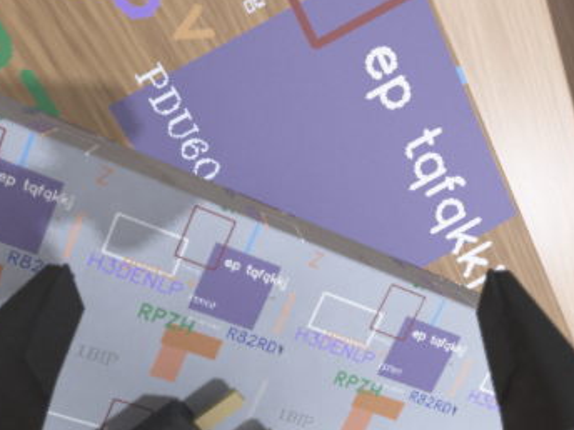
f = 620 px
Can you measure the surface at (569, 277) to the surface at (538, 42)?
Around 0.111 meters
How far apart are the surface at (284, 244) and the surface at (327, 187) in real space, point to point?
Around 0.052 meters
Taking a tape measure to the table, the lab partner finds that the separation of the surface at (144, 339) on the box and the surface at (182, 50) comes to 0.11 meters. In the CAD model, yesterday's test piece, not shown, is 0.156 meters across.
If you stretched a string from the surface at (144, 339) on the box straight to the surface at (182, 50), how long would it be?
0.11 meters
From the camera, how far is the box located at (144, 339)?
Around 0.222 meters
